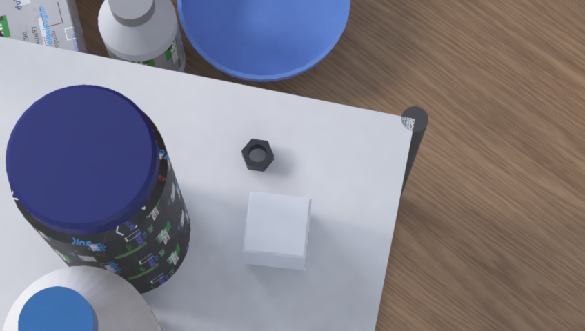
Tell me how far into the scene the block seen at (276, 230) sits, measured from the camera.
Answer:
60.9 centimetres or so.
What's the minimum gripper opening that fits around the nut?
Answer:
Around 1.6 centimetres, I'd say.
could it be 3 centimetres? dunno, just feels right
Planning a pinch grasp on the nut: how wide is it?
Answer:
Maybe 1.6 centimetres.
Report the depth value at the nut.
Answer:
Estimated at 65.2 centimetres.
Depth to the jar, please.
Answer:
Depth: 49.2 centimetres.
